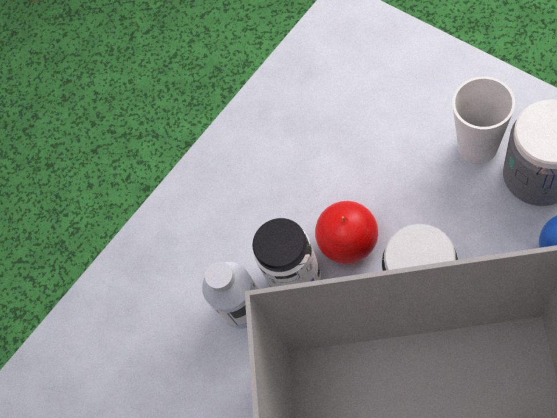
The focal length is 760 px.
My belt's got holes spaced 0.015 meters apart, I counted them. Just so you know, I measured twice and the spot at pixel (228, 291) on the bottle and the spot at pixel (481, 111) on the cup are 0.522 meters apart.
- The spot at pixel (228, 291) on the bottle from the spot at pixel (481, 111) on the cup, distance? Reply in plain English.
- From the spot at pixel (228, 291) on the bottle to the spot at pixel (481, 111) on the cup it is 0.522 meters.
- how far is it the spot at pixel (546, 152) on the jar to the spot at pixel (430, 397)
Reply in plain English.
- The Euclidean distance from the spot at pixel (546, 152) on the jar to the spot at pixel (430, 397) measures 0.409 meters.
